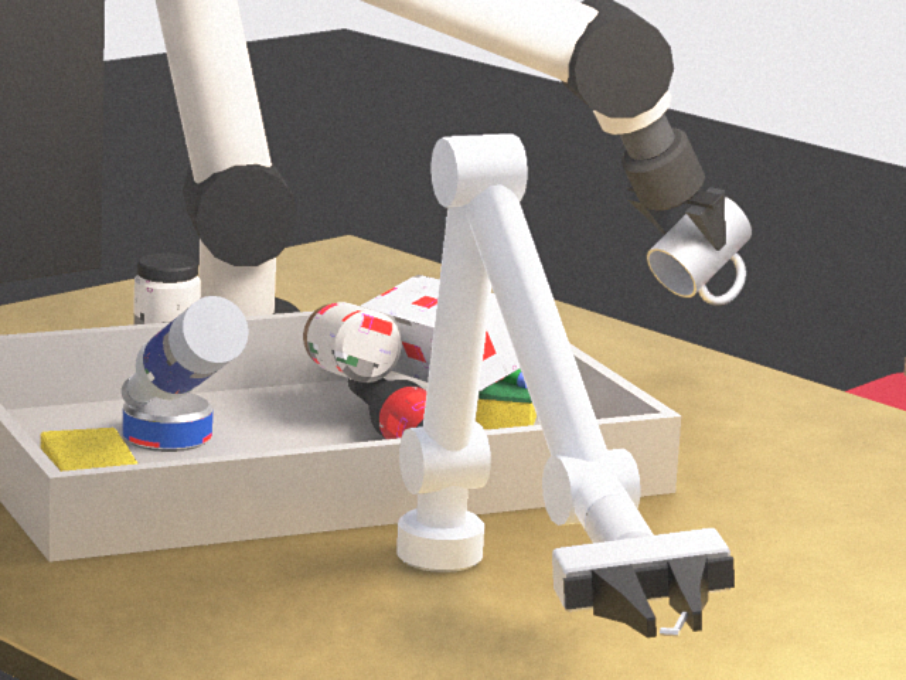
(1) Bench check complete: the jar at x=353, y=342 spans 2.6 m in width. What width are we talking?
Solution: That 2.6 m doesn't fit this picture. I'd estimate 0.07 m.
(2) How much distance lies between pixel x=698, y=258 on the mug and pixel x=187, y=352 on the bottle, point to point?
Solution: Just about 0.78 m.
